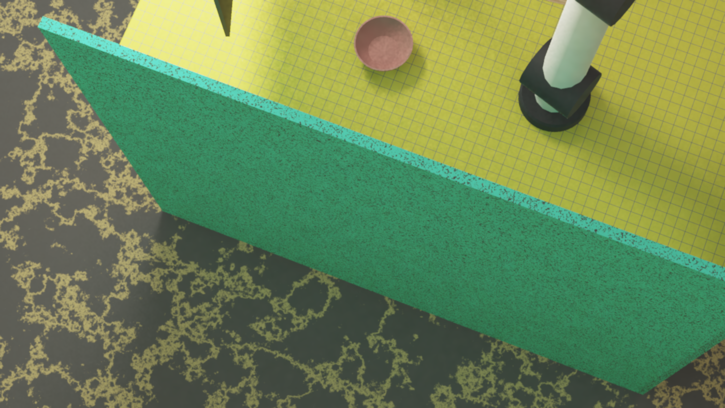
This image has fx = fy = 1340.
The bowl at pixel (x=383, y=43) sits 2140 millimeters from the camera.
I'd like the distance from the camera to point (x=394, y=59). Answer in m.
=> 2.13
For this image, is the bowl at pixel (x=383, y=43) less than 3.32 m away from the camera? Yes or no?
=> yes
